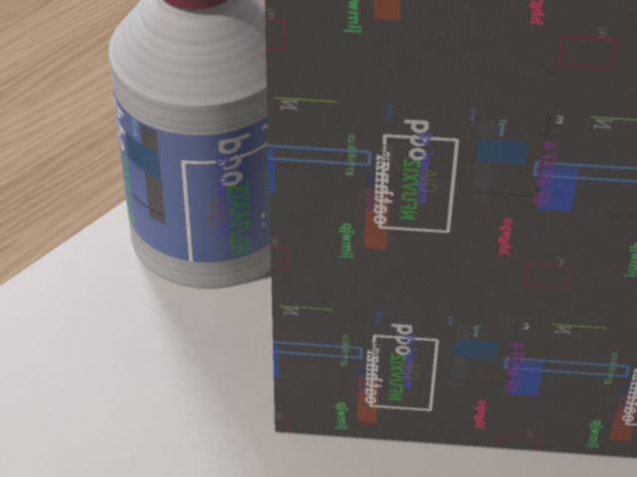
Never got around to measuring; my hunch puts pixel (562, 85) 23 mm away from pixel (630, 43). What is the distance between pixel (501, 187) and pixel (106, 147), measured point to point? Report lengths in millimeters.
roughly 1385 mm

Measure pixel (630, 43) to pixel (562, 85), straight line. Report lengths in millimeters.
Around 22 mm.

